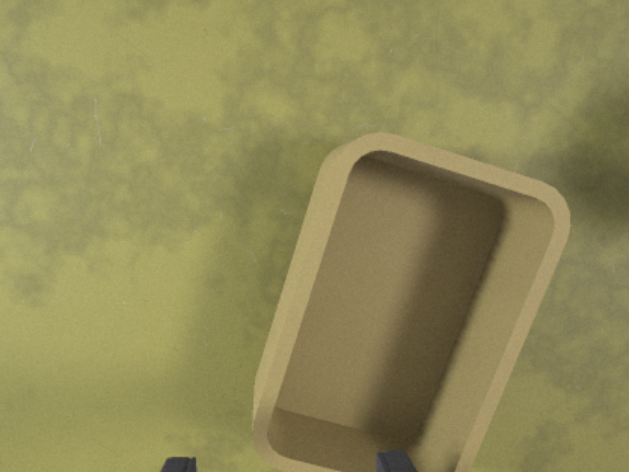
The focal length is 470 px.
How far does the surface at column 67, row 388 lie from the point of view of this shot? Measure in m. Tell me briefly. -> Its depth is about 0.236 m.
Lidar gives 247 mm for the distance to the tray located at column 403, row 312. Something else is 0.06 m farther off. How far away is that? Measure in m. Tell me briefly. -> It works out to 0.307 m.
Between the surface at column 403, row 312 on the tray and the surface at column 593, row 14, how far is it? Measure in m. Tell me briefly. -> I get 0.167 m.
